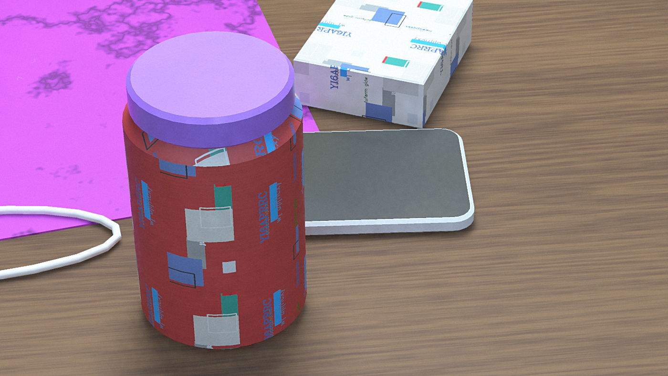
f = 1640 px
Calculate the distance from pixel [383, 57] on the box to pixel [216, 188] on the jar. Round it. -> The distance is about 22 cm.
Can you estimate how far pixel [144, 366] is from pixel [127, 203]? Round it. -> Roughly 12 cm.
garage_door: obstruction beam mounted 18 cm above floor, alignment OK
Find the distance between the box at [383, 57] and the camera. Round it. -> Somewhere near 85 cm.
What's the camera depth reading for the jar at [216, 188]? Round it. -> Its depth is about 65 cm.
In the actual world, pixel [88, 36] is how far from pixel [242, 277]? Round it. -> Just about 28 cm.
